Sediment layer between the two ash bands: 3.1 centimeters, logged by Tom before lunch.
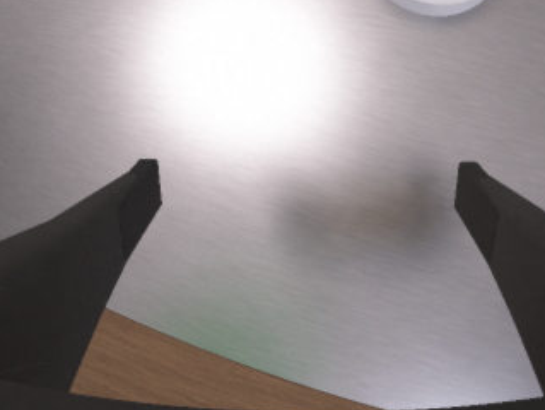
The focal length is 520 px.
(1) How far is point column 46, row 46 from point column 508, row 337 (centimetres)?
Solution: 28.7 centimeters.
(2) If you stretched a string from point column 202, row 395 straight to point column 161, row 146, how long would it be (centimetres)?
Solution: 116.2 centimeters.
